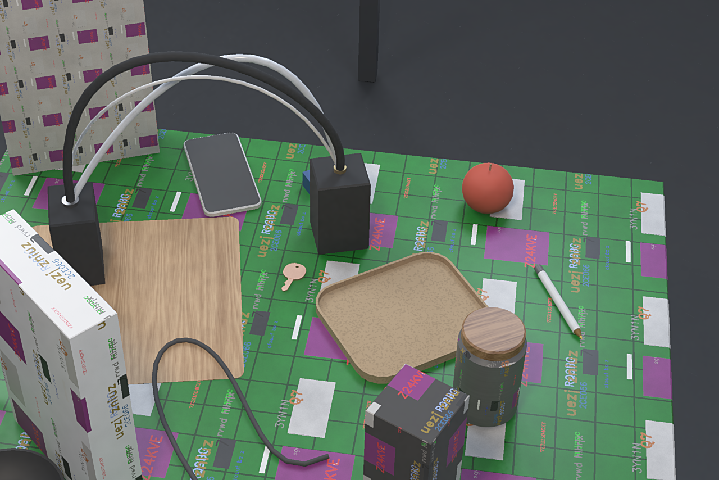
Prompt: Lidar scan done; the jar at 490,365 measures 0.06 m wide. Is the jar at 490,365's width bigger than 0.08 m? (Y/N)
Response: N.

